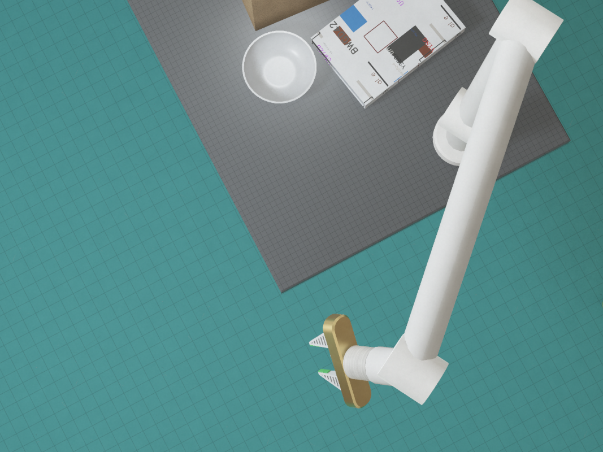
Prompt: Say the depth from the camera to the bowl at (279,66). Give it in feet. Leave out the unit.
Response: 8.6

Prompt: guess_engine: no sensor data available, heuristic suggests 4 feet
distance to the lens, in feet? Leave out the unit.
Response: 8.6

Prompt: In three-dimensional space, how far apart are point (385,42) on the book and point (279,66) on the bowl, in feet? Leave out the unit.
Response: 0.6

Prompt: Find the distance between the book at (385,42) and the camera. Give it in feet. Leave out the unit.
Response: 8.5

